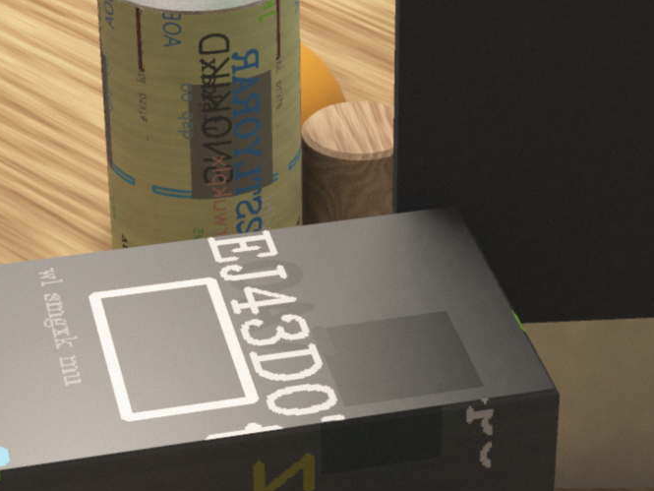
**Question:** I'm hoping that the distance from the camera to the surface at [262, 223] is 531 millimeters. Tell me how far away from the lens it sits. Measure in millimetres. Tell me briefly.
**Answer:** Close to 616 millimeters.

